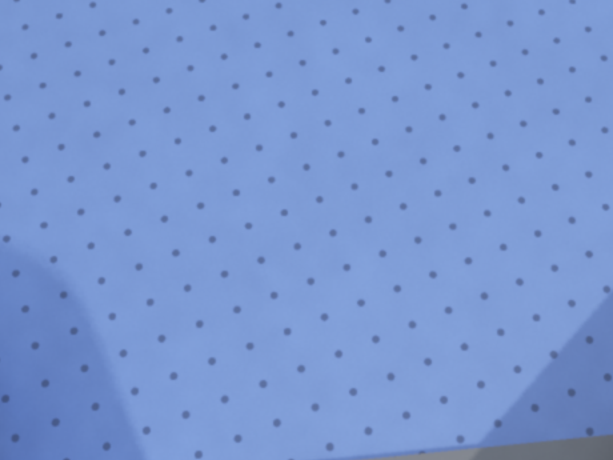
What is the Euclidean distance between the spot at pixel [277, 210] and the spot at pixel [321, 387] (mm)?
approximately 64 millimeters
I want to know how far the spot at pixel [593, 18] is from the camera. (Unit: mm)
approximately 279 millimeters
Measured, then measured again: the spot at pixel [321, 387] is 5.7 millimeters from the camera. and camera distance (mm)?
Roughly 246 millimeters. The 5.7 millimeters figure must have the wrong number or unit.
